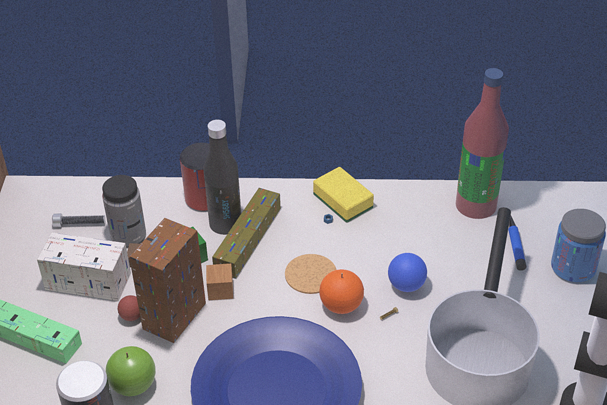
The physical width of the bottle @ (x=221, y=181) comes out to 0.06 meters.
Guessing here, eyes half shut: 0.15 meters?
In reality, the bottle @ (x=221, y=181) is 0.06 meters wide.
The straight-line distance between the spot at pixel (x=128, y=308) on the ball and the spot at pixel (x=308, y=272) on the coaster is 0.32 meters.
